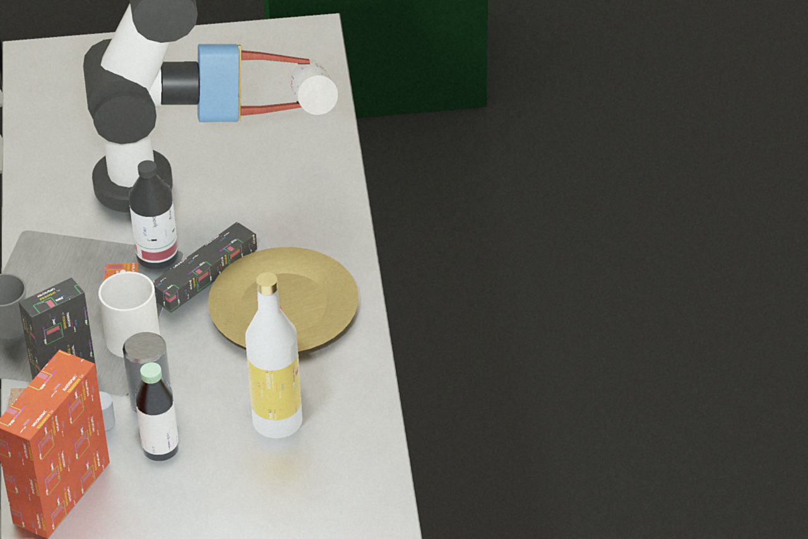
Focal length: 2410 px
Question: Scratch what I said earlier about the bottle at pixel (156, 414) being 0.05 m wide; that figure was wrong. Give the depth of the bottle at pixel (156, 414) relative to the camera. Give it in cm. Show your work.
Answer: True span ≈ 5.4 cm
Edge pixels: (138, 414), (174, 409)
Span in pixels = √((174 - 138)² + (414 - 409)²) = 36 px
Distance = focal length · true span / span in pixels = 2410 · 5.4 / 36 = 361.5 cm
